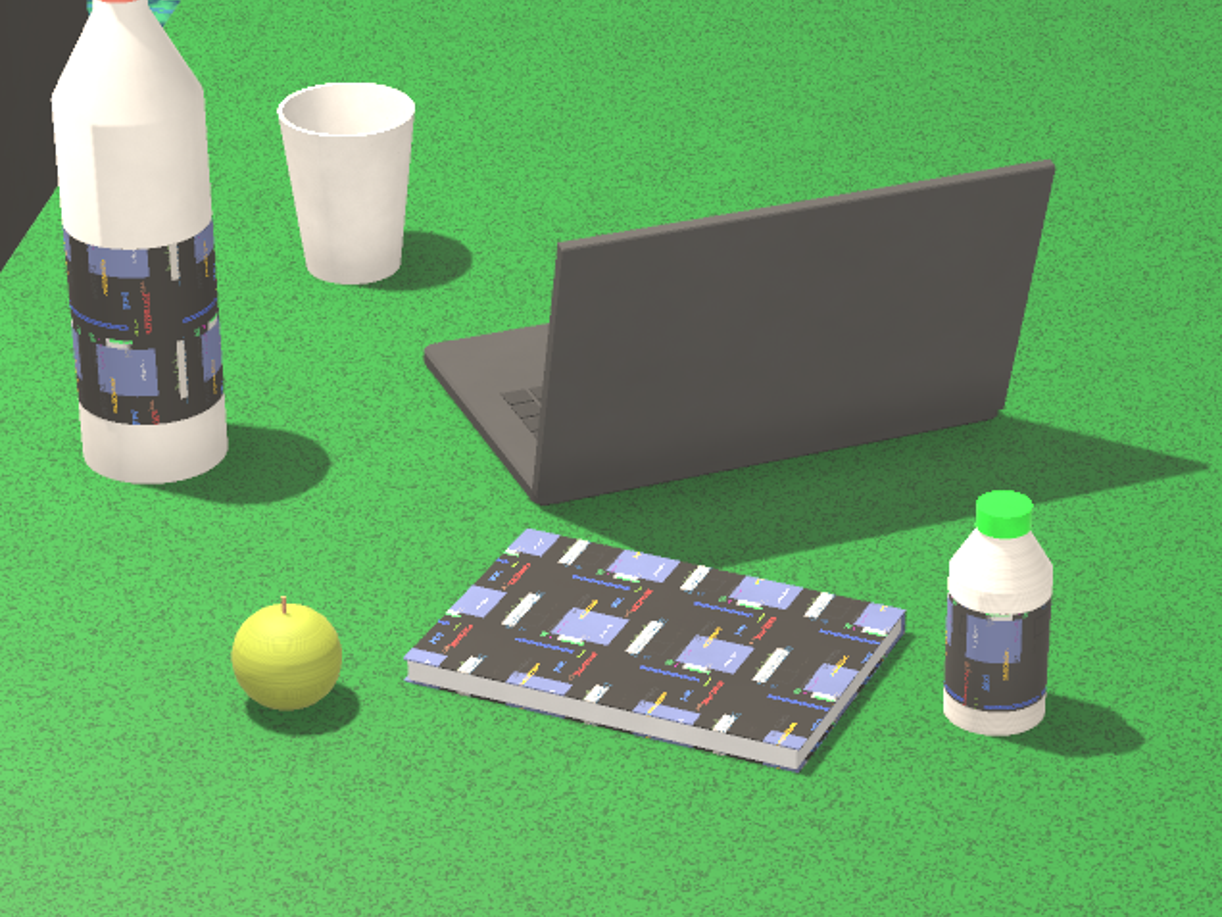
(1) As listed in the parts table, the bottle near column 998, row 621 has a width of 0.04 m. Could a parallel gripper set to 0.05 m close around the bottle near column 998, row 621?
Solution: yes
